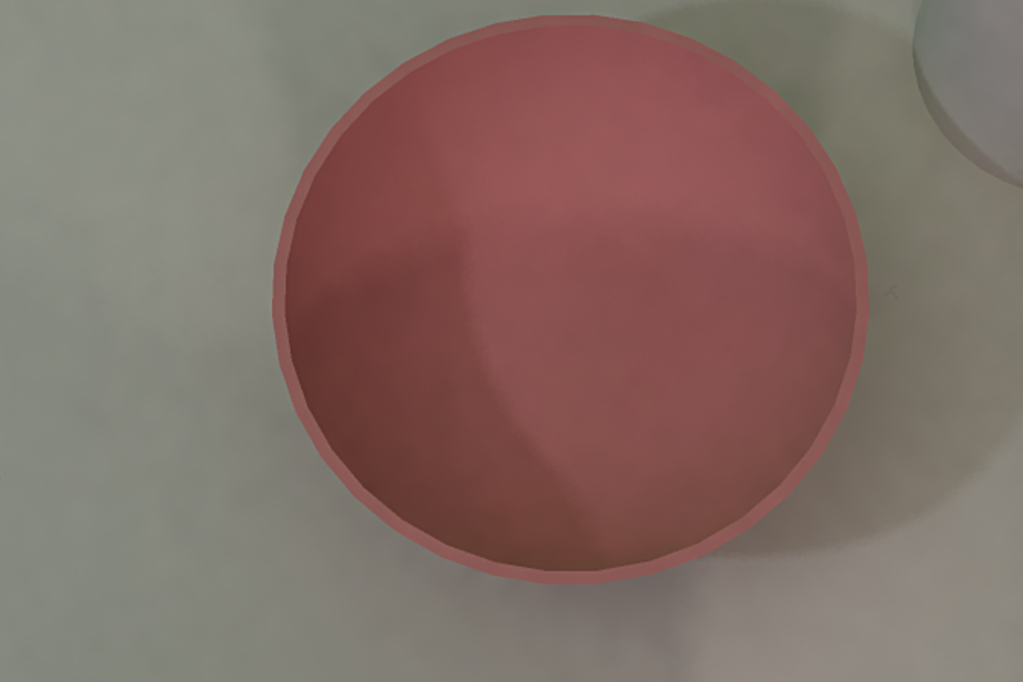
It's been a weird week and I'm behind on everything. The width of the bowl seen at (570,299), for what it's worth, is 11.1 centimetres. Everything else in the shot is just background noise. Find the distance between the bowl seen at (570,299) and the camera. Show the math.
Actual size ~ 11.1 cm (from the question)
Edges: (272, 299), (868, 299)
Apparent size = 868 - 272 = 596 px
Focal length ~ 2380 px
Depth = focal length * actual size / apparent size = 2380 * 11.1 / 596 = 44.3 cm
